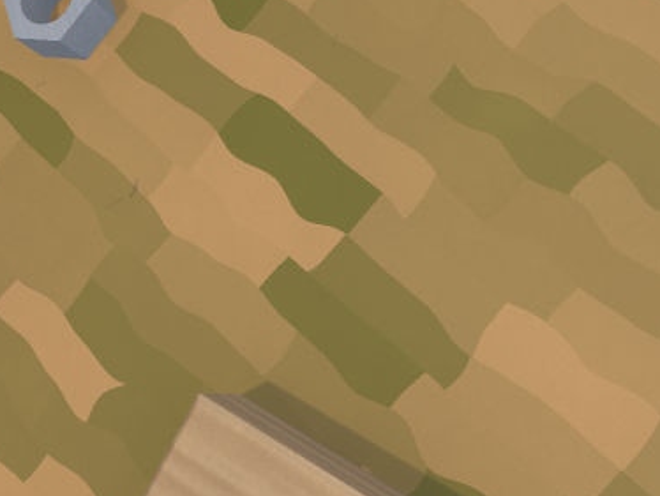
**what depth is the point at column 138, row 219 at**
roughly 17.3 cm

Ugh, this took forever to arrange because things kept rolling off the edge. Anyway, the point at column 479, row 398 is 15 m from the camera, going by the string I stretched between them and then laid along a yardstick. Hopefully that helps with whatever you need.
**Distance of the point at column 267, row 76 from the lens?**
roughly 17.1 cm

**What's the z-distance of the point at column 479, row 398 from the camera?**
I think there's been a mix-up: it looks like 14.7 cm, not 15 m.

